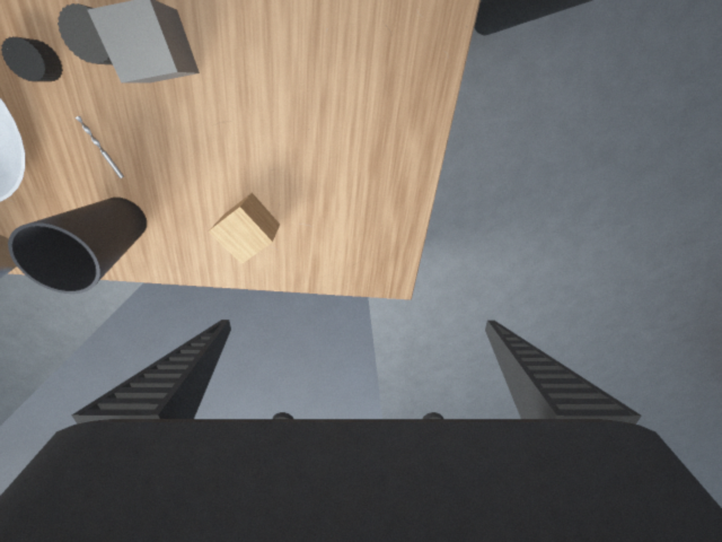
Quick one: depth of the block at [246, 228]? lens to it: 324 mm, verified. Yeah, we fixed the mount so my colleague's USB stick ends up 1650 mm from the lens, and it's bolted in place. 324 mm.
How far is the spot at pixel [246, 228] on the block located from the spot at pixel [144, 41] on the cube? Approx. 161 mm.
